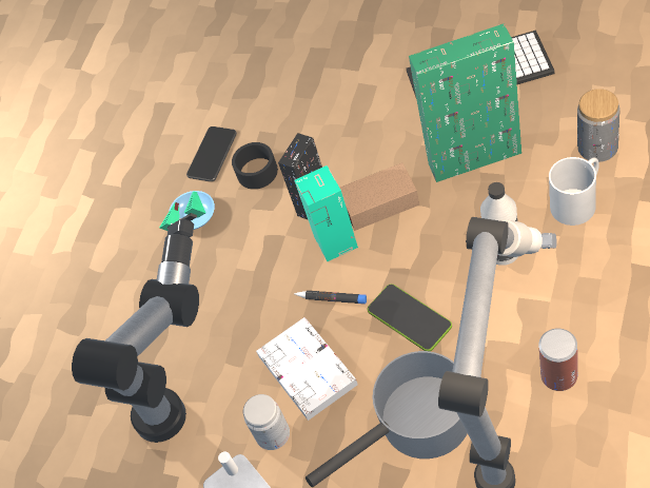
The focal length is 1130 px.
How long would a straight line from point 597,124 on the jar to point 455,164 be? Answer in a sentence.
My estimate is 30 centimeters.
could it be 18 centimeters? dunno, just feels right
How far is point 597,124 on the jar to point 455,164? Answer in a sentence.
I'd say 30 centimeters.
